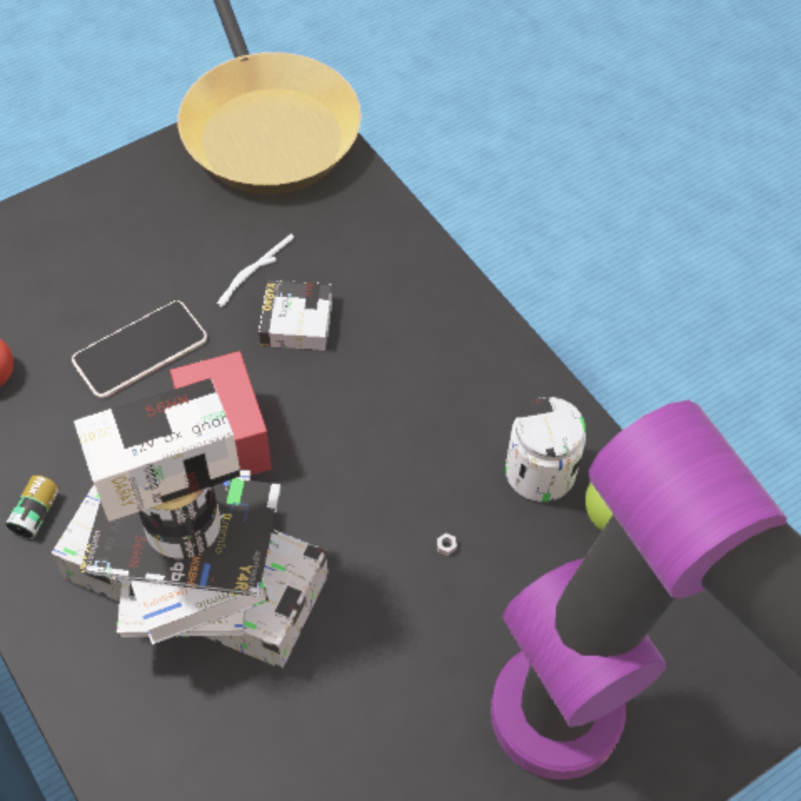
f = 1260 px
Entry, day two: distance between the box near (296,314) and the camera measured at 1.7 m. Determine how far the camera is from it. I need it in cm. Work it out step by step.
Depth = 170.0 cm (your figure)
No estimate is needed, so the answer is 170.0 cm.
